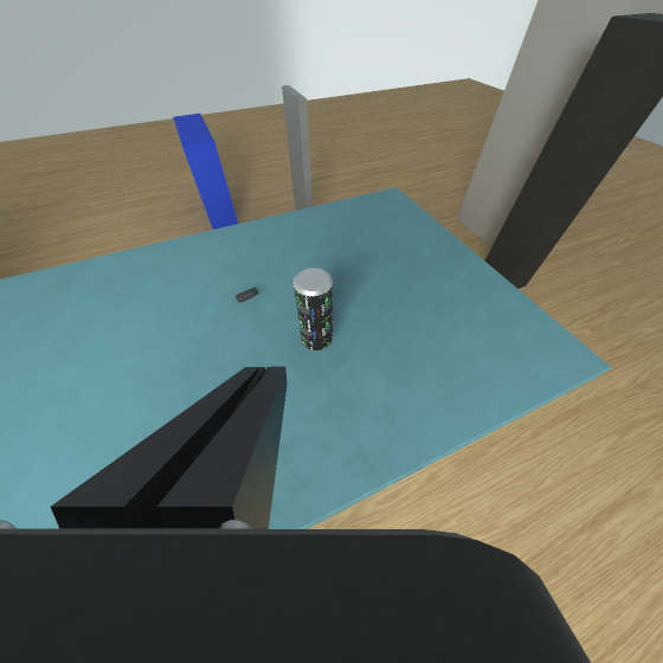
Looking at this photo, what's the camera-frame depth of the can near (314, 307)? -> 38.5 cm
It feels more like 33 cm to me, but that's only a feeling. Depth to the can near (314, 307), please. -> 38.5 cm
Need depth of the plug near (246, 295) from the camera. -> 53.3 cm
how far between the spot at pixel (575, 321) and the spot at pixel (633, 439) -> 64.8 cm
